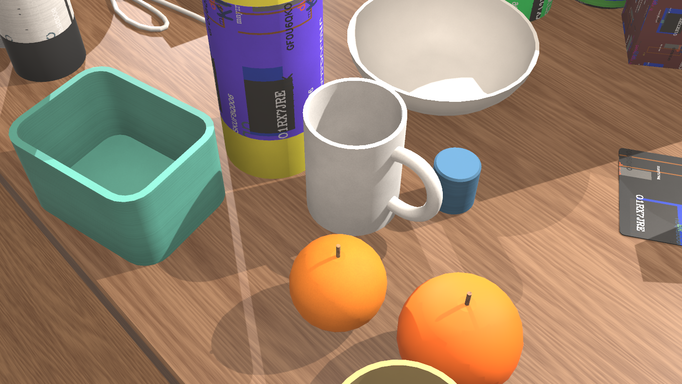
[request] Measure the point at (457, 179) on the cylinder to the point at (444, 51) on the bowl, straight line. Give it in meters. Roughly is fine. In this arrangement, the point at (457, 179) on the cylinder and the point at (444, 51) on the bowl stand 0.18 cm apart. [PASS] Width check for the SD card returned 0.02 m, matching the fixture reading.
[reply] It looks closer to 0.18 m, so I'd double-check that 0.18 cm.
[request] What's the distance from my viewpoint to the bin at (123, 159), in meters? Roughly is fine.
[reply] About 0.56 m.
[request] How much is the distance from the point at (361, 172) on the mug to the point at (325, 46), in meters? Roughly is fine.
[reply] About 0.22 m.
